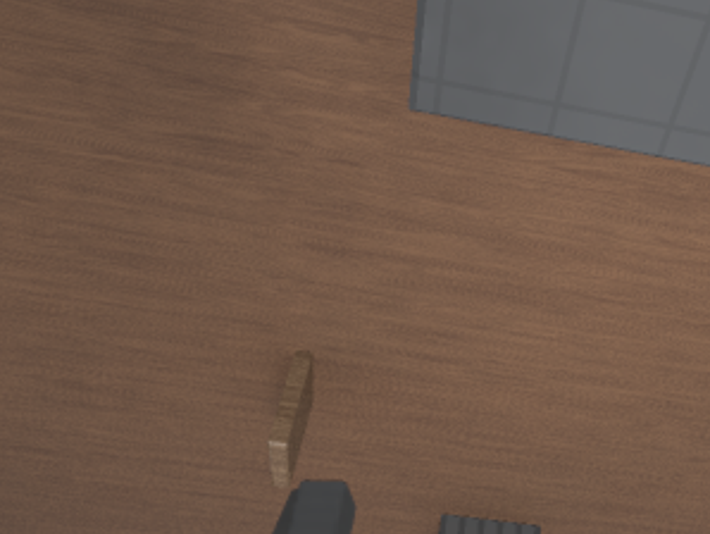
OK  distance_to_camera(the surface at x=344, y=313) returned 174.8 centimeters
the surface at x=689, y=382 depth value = 169.8 centimeters
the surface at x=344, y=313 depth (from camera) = 174.8 centimeters
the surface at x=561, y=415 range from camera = 186.4 centimeters
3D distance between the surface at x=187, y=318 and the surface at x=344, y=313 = 34.1 centimeters
